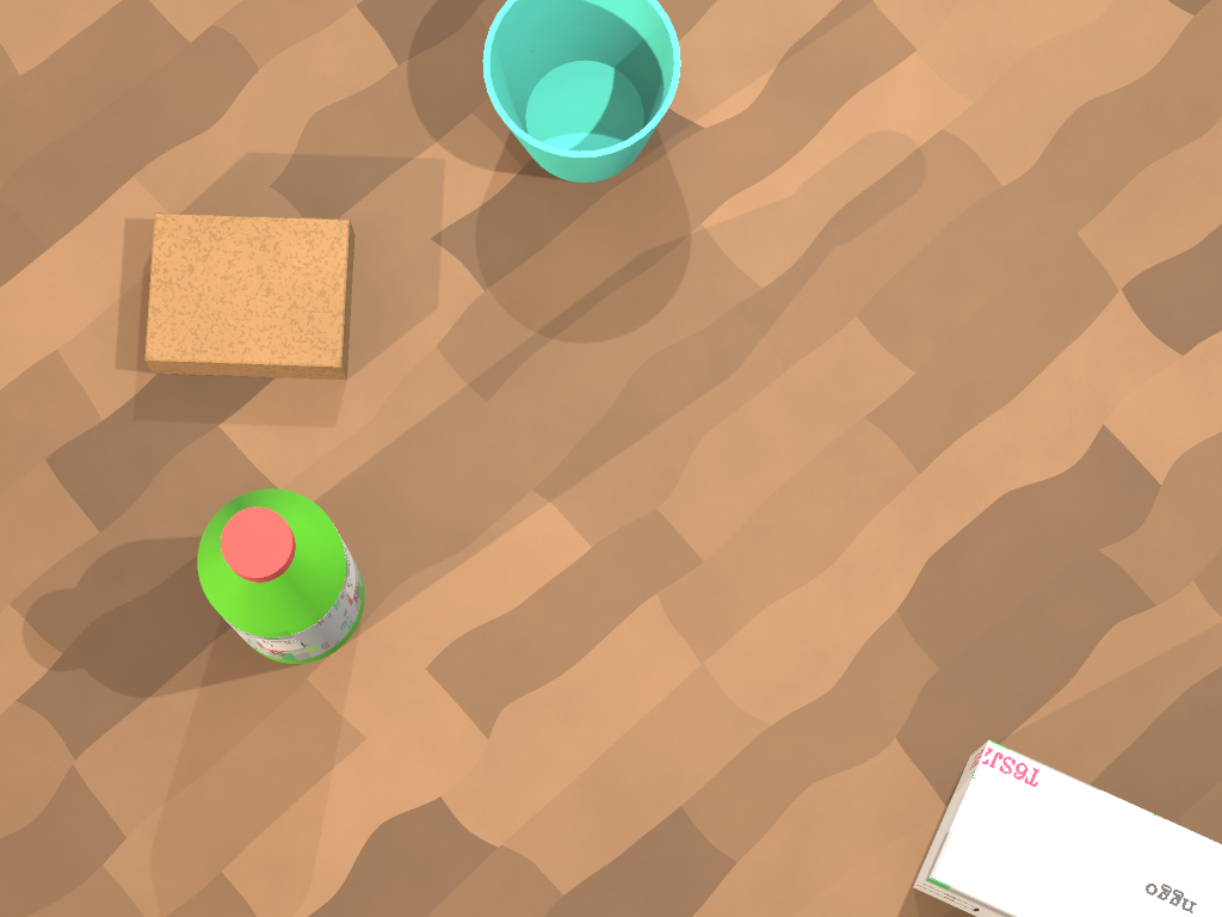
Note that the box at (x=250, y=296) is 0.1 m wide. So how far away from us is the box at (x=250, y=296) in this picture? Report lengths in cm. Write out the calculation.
Physical span ≈ 10.0 cm (as stated)
Opposite edges: (149, 292), (351, 299)
Span in the image = √((351 − 149)² + (299 − 292)²) = 202 px
Focal length ≈ 3130 px
Depth = focal length × physical span / span in the image = 3130 × 10.0 / 202 = 155.0 cm
